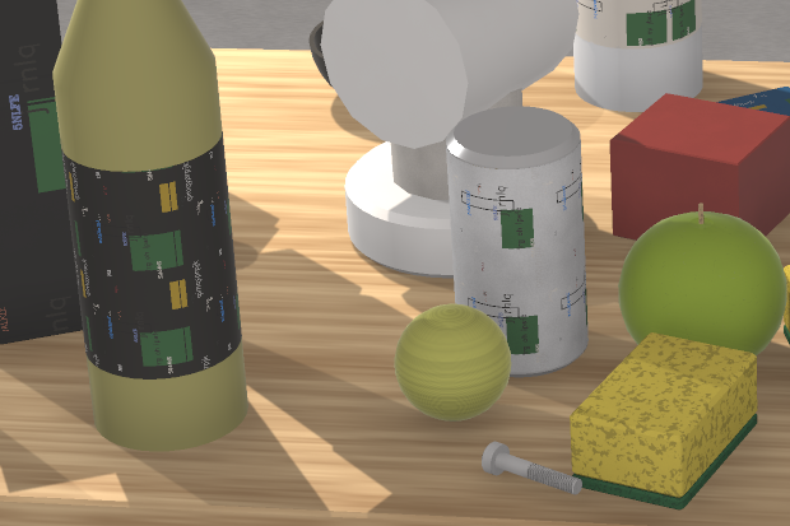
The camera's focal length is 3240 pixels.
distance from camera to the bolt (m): 1.52
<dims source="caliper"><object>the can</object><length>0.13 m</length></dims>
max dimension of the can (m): 0.13
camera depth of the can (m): 1.53
